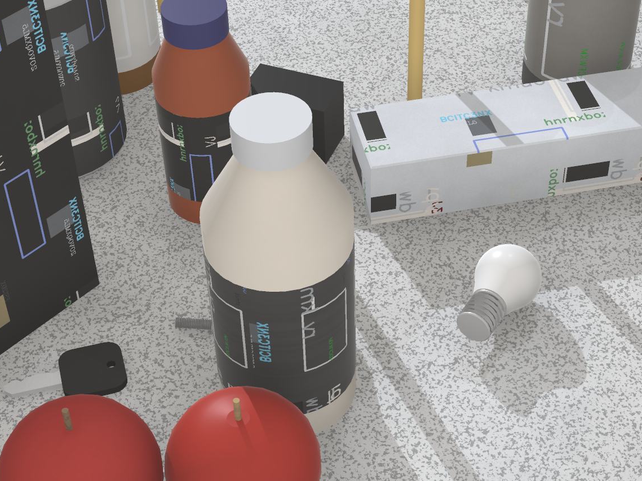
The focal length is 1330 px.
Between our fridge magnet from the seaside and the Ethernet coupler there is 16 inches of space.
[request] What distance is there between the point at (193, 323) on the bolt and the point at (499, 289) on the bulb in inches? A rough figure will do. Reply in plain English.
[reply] Just about 5 inches.
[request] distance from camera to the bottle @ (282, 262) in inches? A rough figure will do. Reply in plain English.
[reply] 19 inches or so.
